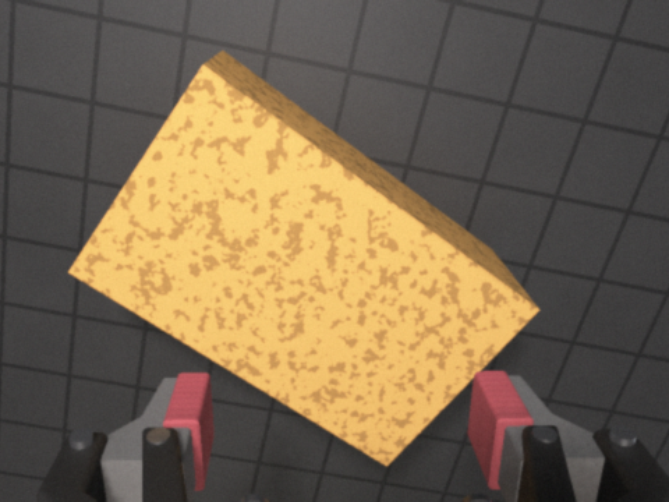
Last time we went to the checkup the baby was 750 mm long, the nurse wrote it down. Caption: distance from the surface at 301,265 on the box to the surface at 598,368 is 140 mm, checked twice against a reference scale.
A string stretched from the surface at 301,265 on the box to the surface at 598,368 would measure 140 mm.
